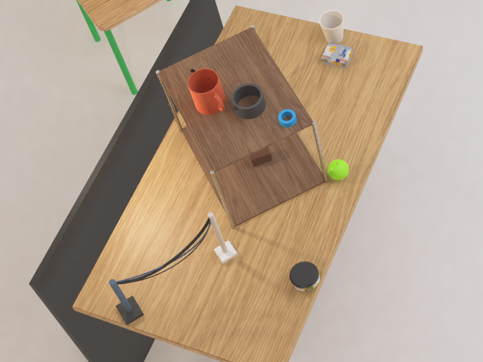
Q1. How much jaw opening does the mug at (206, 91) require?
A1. 0.09 m

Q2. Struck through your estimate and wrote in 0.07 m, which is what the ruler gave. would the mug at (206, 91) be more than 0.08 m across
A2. No

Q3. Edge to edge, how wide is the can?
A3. 0.06 m

